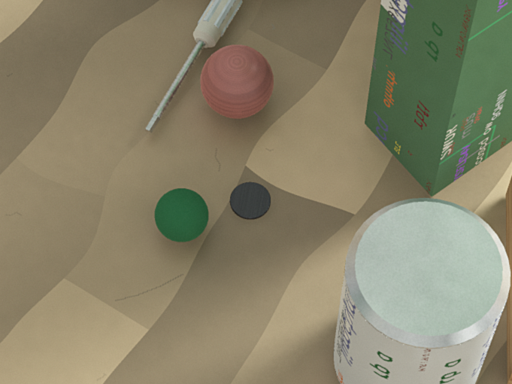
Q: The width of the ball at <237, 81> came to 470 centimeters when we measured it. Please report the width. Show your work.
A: 470 centimeters can't be right, so I'll go by the picture.
Distance ≈ 80.7 cm
Endpoints: (201, 81), (273, 81)
Size in the image = 273 − 201 = 72 px
Focal length ≈ 1510 px
Actual size = distance × size in the image ÷ focal length = 80.7 × 72 ÷ 1510 = 3.8 cm
